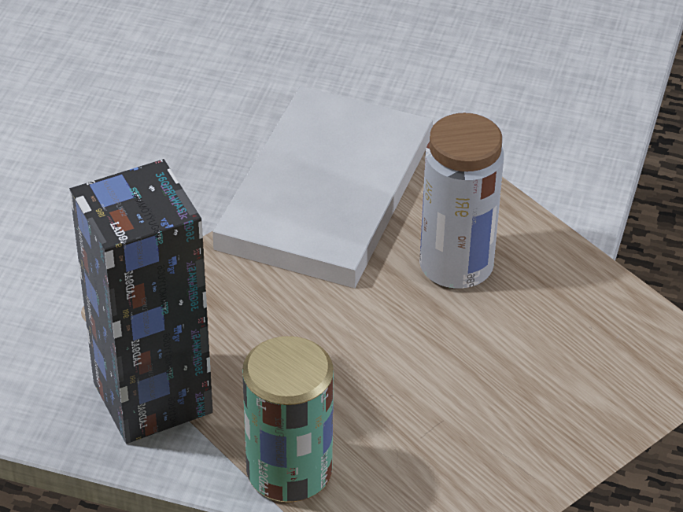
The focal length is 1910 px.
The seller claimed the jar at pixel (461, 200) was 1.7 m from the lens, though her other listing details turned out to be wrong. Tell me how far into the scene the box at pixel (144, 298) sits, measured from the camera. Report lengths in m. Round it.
Approximately 1.4 m.

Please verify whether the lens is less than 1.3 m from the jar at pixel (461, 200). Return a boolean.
False

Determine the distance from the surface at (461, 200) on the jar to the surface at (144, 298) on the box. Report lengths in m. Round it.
Roughly 0.3 m in a straight line.

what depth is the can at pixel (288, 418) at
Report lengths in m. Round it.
Approximately 1.4 m.

